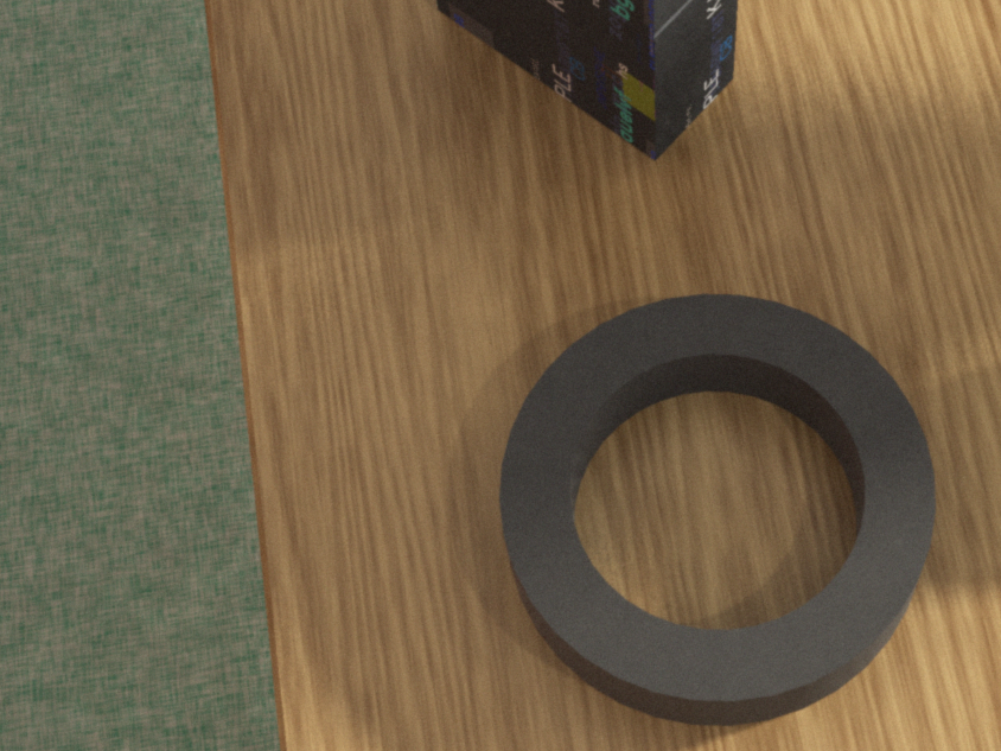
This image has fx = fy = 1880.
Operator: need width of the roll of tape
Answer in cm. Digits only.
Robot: 11.1
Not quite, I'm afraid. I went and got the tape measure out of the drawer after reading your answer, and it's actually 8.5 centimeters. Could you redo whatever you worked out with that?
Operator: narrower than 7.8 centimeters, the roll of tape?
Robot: no
